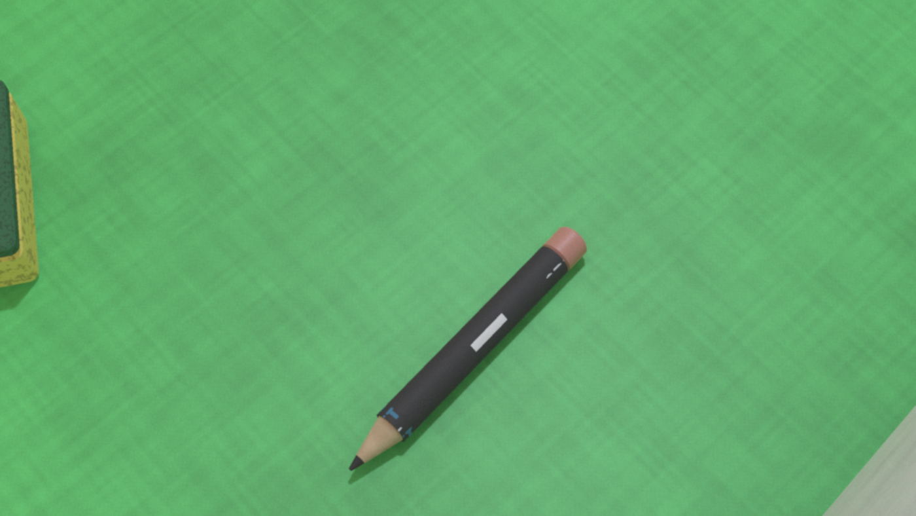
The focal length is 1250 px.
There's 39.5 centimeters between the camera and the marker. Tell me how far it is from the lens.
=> No need to estimate: it's 39.5 centimeters.
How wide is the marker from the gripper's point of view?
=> 1.2 centimeters wide.
